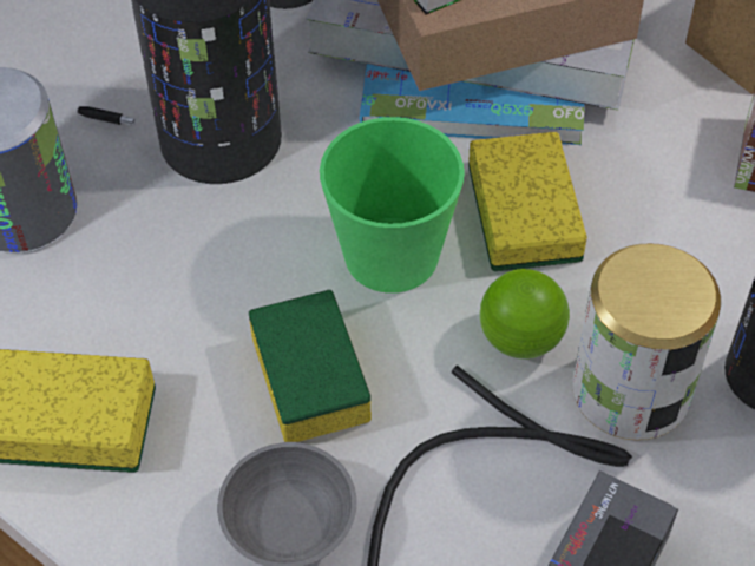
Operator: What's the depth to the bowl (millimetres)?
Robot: 849 mm
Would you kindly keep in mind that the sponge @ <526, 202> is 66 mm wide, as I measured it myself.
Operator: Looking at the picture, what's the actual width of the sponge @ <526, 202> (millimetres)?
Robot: 66 mm
